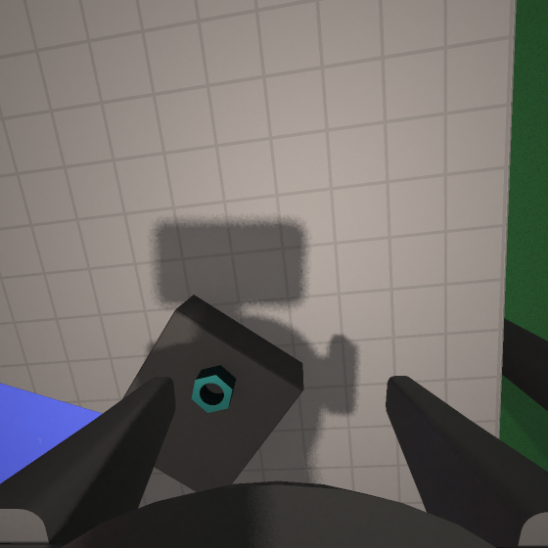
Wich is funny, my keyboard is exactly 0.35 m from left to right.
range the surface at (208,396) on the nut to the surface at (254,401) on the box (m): 0.025
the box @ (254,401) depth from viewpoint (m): 0.163
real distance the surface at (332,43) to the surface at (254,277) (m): 0.128
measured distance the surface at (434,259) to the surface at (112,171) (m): 0.19
